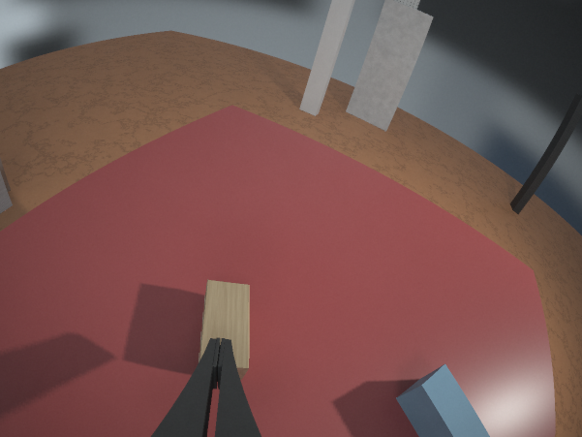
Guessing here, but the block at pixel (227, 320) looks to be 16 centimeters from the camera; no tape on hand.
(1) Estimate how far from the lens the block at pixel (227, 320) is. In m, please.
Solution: Around 0.194 m.
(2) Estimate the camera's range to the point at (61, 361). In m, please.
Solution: It's about 0.15 m away.
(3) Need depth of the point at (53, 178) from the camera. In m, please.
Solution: Close to 1.197 m.
